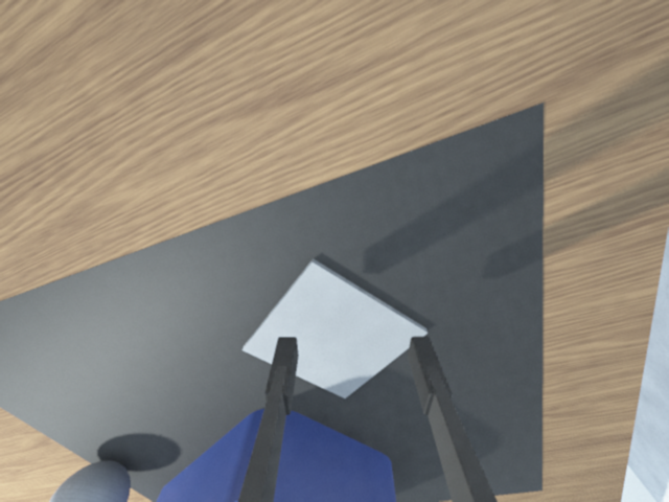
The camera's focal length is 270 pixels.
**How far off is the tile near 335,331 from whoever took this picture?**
0.185 metres.

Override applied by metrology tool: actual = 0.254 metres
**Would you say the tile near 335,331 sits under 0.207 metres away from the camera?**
No.

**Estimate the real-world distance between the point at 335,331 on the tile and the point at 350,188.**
0.137 metres.

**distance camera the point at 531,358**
0.272 metres.

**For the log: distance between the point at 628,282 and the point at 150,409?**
0.528 metres.

